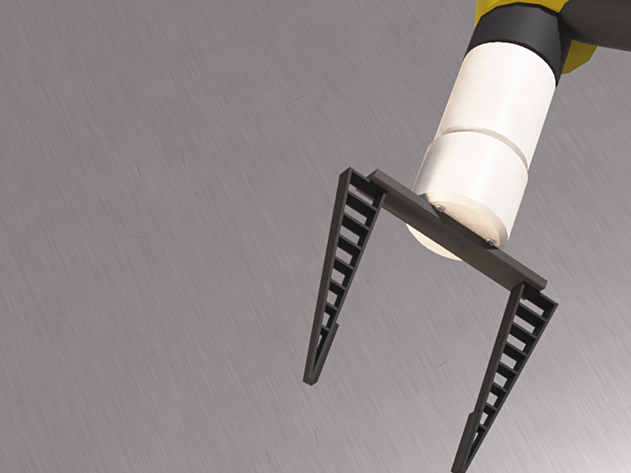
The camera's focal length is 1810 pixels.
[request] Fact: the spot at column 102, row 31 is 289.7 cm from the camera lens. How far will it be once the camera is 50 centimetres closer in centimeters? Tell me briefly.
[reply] It works out to 239.7 centimetres.
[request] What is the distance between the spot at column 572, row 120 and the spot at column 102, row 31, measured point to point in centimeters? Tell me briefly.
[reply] It comes to 75.7 centimetres.
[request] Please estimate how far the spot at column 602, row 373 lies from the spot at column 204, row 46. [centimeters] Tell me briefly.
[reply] It comes to 83.6 centimetres.
